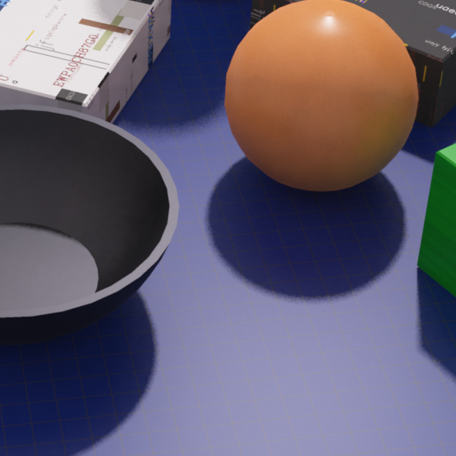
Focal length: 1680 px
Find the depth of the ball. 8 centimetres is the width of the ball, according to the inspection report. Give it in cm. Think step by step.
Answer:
Actual span ≈ 8.0 cm (from the question)
Opposite edges: (252, 163), (388, 27)
Span in pixels = √((388 − 252)² + (163 − 27)²) = 192 px
Depth = focal length × actual span ÷ span in pixels = 1680 × 8.0 ÷ 192 = 70.0 cm
